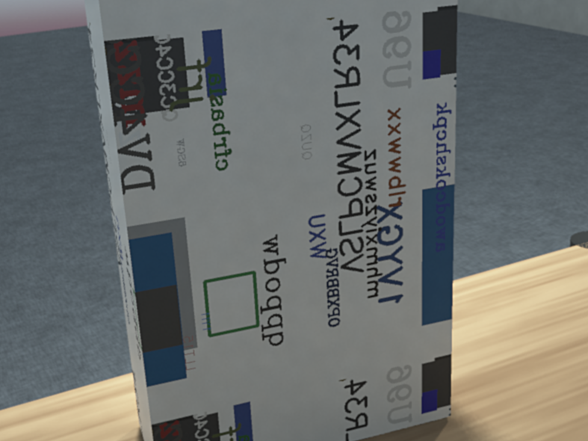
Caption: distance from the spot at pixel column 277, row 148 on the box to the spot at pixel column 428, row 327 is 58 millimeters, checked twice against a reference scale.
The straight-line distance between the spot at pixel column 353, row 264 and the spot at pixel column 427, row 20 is 53 millimeters.
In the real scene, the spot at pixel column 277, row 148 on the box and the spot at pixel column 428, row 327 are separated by 58 millimeters, point to point.
